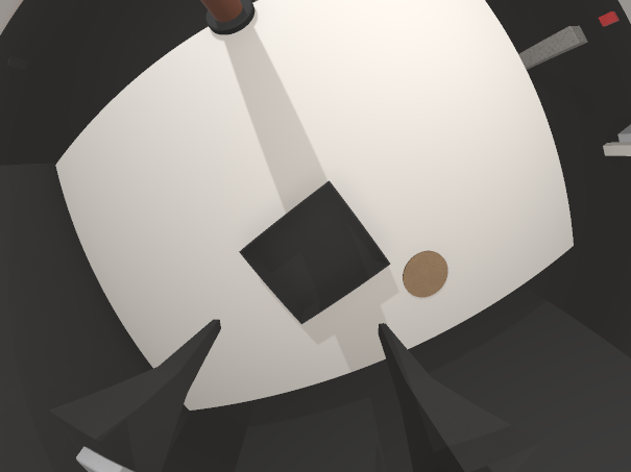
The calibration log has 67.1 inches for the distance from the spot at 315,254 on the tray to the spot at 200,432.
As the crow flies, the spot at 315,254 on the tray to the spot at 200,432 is 67.1 inches.
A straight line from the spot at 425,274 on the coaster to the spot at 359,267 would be 3.5 inches long.
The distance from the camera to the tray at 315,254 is 12.4 inches.
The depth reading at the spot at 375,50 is 10.3 inches.
